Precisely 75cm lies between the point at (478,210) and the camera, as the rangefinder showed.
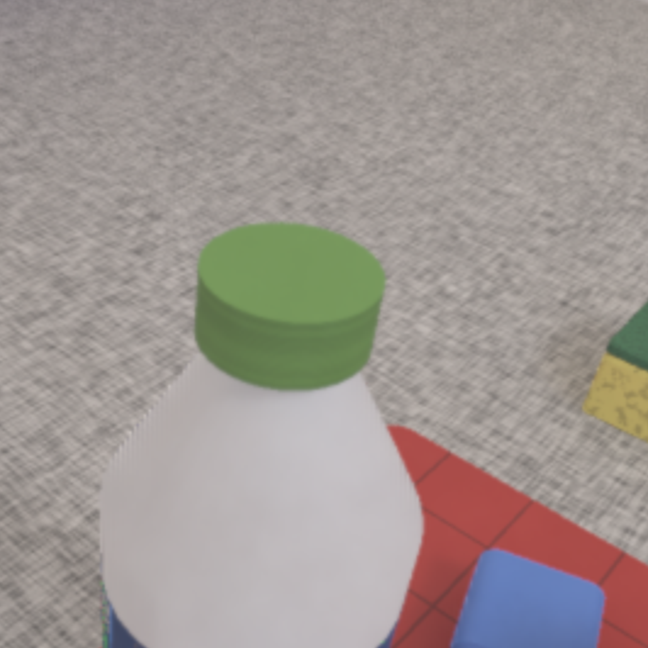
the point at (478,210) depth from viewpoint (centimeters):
75
